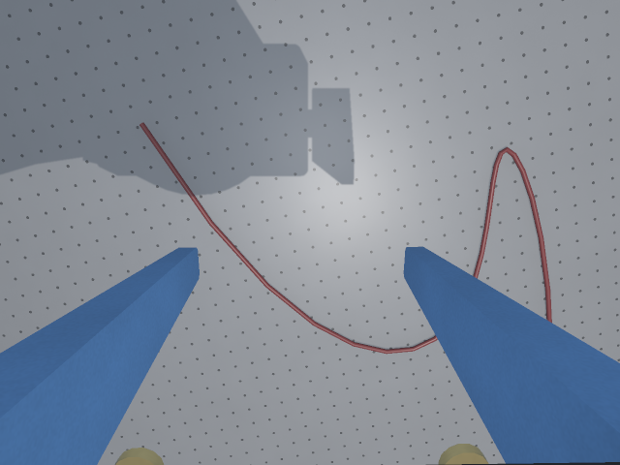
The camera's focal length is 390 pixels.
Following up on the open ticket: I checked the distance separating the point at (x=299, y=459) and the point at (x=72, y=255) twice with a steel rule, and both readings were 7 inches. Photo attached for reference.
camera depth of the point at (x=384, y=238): 8.2 inches.
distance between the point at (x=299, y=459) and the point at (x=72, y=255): 7 inches.
